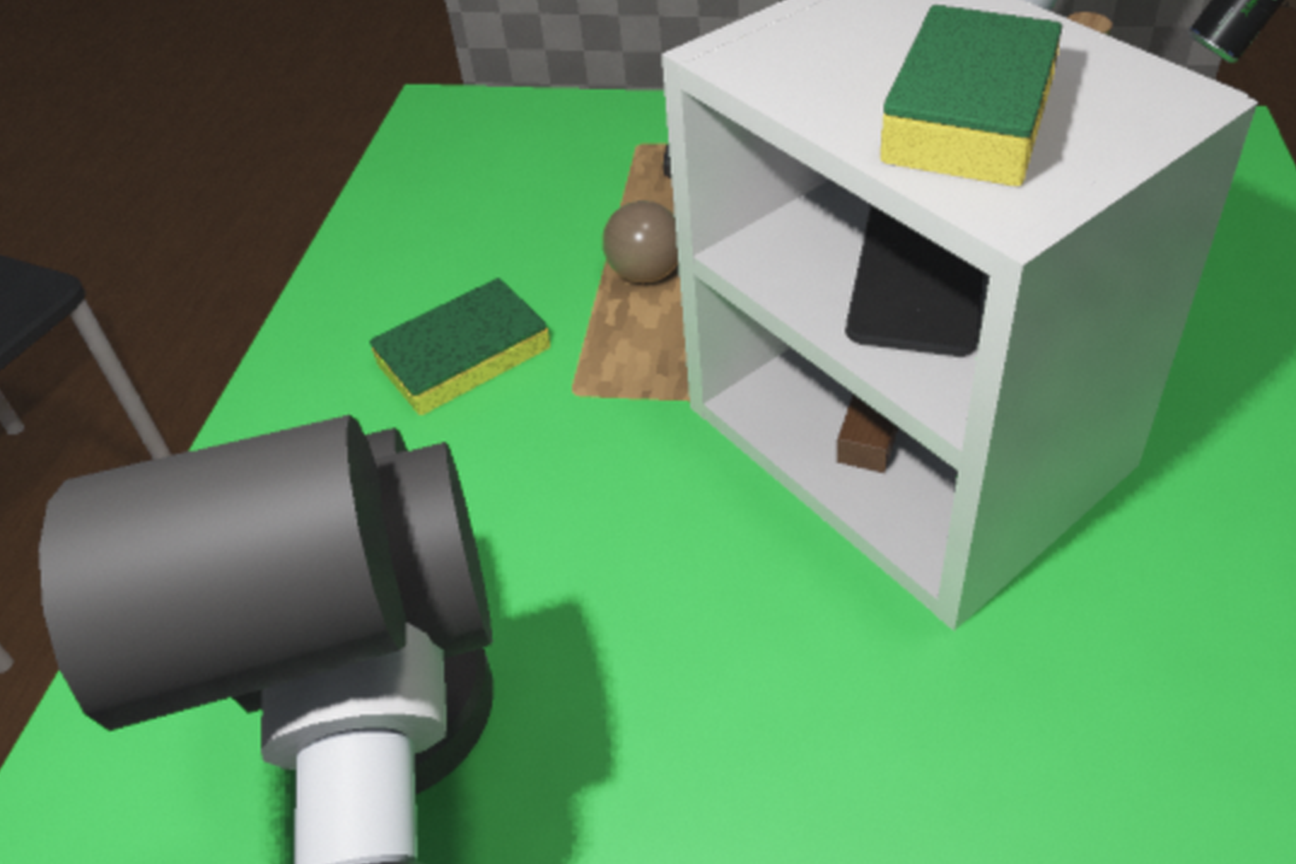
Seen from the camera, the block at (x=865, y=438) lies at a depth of 744mm.
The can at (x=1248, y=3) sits 1003mm from the camera.
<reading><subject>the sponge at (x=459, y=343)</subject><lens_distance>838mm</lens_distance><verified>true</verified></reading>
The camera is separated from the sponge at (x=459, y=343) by 838mm.
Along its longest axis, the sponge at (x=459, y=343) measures 116mm.
